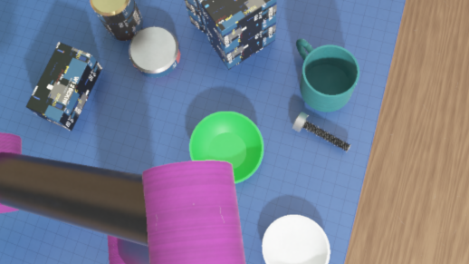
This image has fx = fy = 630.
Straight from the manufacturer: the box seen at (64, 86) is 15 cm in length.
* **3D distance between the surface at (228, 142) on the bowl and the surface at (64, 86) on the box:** 34 cm
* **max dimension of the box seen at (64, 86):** 15 cm
